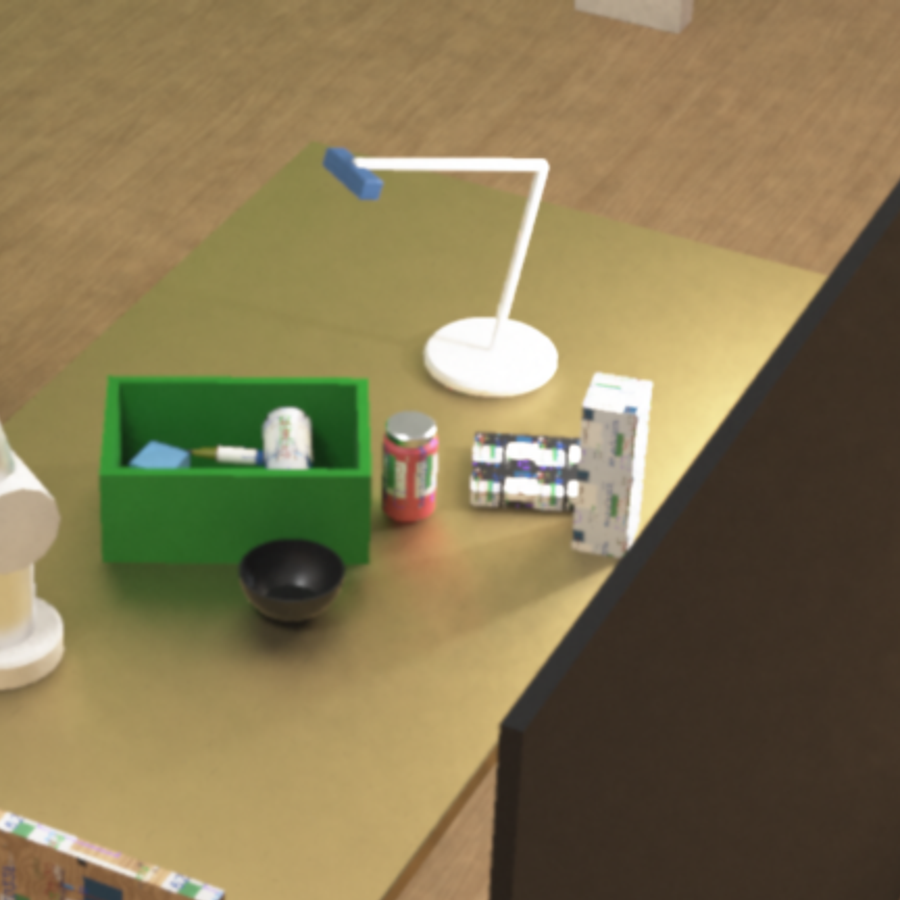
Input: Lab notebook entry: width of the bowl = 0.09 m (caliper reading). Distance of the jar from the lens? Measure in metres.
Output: 2.77 m from the camera.
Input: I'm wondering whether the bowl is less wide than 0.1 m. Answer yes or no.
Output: Yes.
